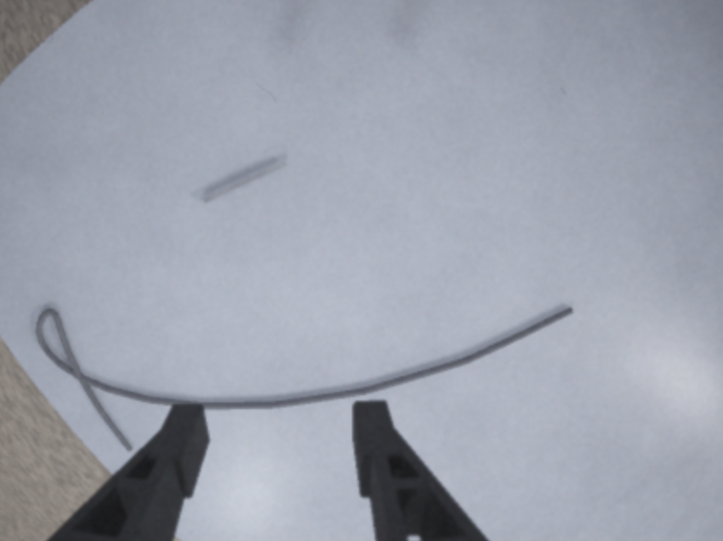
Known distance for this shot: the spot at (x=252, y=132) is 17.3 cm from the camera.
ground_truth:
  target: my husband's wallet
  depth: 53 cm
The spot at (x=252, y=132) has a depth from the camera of 17.3 cm.
